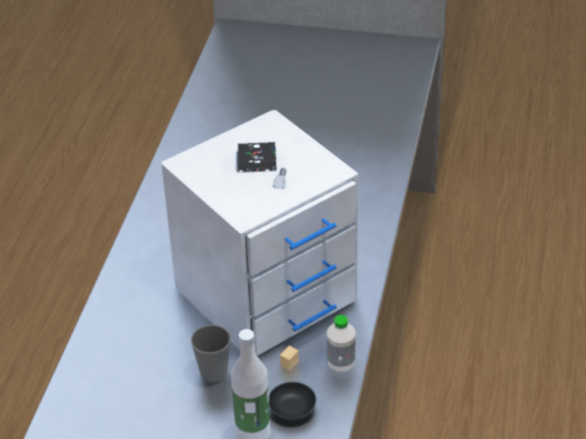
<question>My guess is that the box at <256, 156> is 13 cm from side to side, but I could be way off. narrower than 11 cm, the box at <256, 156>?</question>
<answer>Yes</answer>
